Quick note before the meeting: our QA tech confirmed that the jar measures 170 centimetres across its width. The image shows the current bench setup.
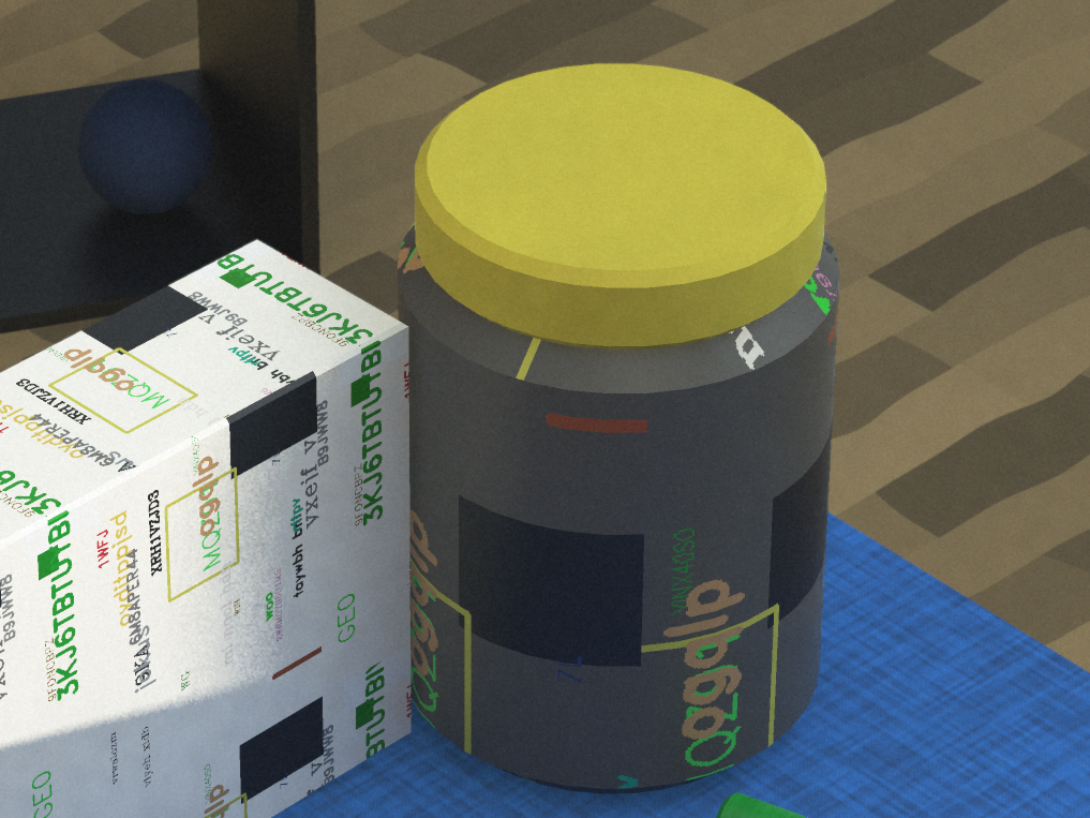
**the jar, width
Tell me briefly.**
About 6.9 centimetres, going by the photo. Is 170 centimetres a typo?

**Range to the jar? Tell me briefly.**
About 81.6 centimetres from the camera.

